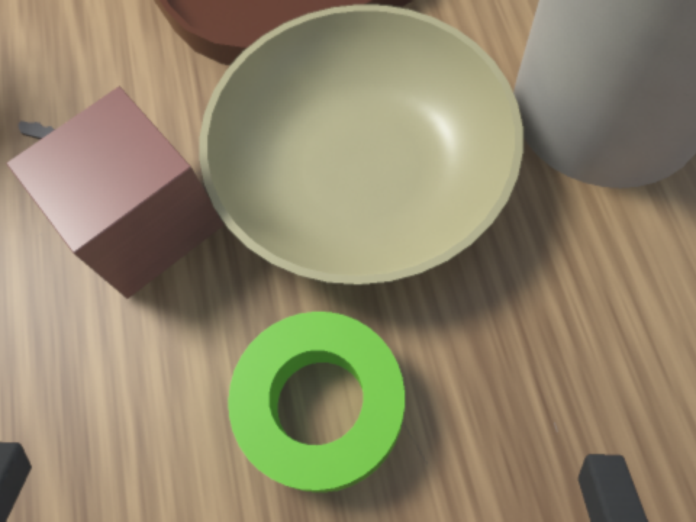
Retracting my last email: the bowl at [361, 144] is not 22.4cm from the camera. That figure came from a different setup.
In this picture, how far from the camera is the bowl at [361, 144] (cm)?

About 27.4cm.

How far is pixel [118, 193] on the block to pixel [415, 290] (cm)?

About 11.3cm.

